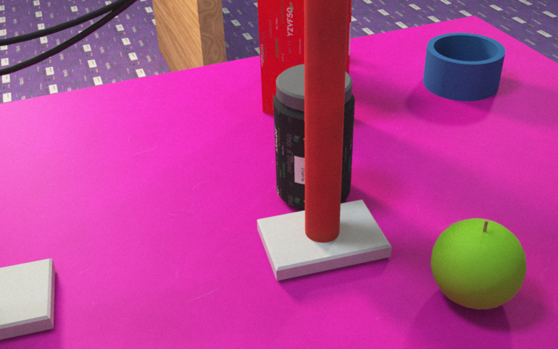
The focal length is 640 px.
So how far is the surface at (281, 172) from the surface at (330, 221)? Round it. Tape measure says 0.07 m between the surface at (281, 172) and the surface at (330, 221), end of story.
0.07 m
